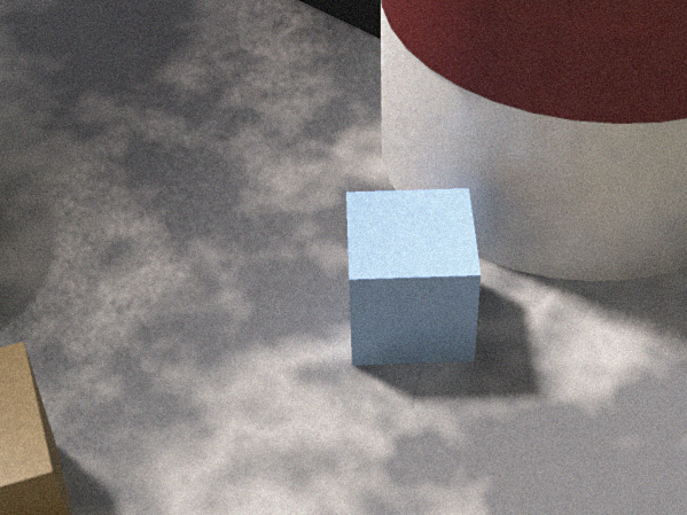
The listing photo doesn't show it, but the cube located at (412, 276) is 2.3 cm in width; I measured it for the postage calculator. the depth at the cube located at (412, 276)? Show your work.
Real span ~ 2.3 cm (given)
Endpoints: (349, 278), (479, 274)
Span in pixels = sqrt((479 - 349)**2 + (278 - 274)**2) = 130 px
Focal length ~ 1210 px
Depth = focal length * real span / span in pixels = 1210 * 2.3 / 130 = 21.4 cm
